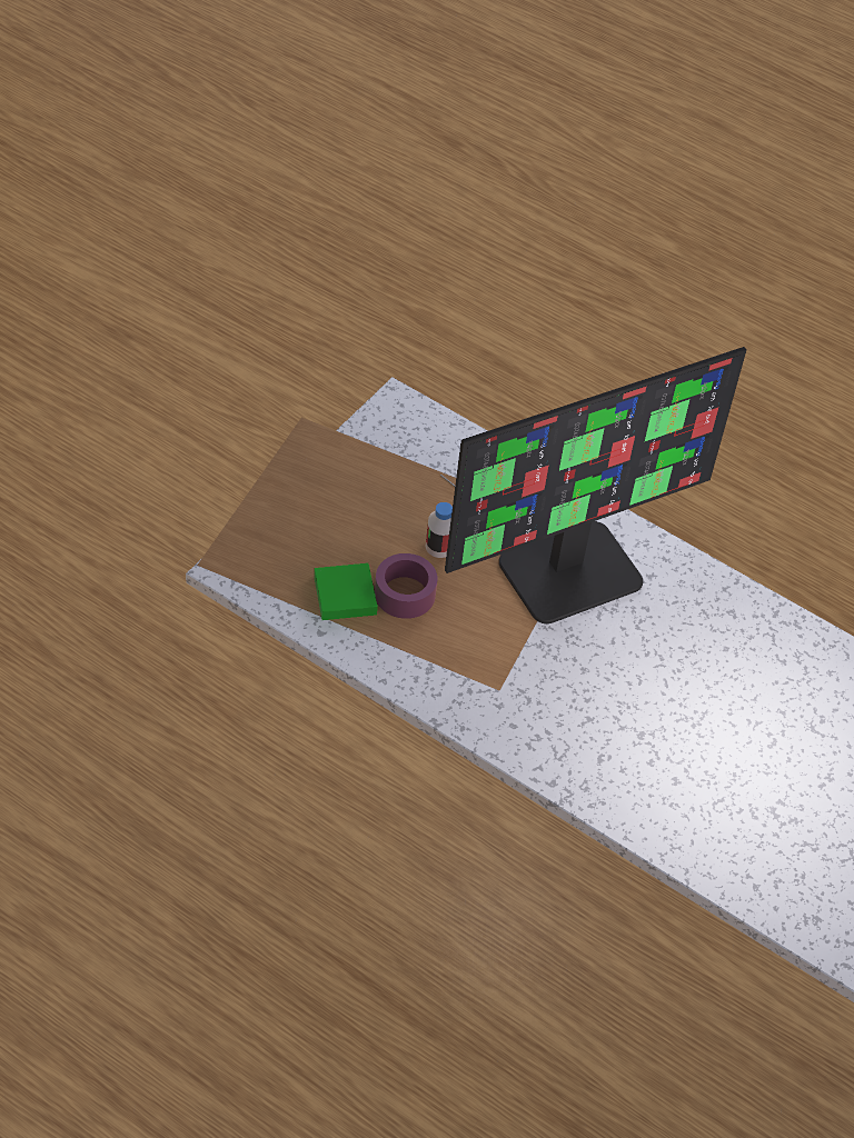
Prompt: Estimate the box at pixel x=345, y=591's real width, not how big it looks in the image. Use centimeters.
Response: 10cm

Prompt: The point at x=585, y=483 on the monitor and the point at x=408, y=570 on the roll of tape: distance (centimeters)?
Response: 36cm

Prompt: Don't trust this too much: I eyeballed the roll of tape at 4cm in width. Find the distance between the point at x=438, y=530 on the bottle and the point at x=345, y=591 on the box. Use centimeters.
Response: 20cm

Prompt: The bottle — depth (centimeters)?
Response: 340cm

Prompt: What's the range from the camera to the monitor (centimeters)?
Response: 326cm

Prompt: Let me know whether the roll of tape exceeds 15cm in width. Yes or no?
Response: no

